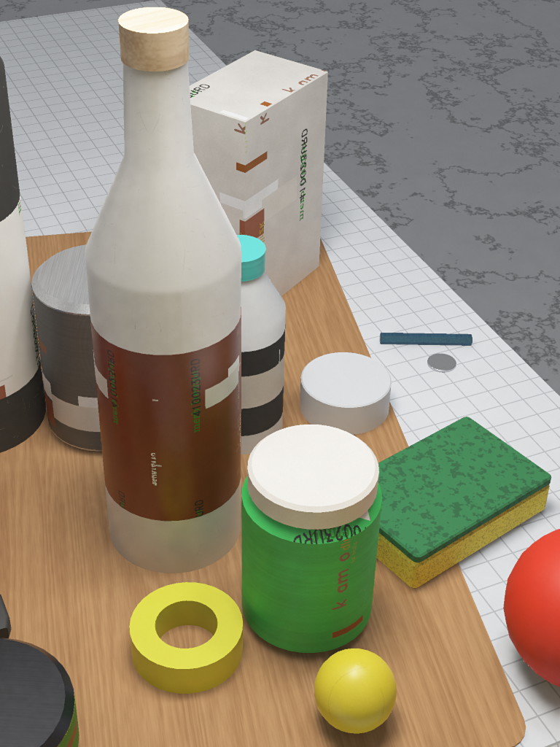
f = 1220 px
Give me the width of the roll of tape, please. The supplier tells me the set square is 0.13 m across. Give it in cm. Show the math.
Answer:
Depth ≈ 61.7 cm
Edges: (130, 637), (242, 637)
Size in pixels = 242 - 130 = 112 px
Real size = depth · size in pixels / focal length = 61.7 · 112 / 1220 = 5.7 cm
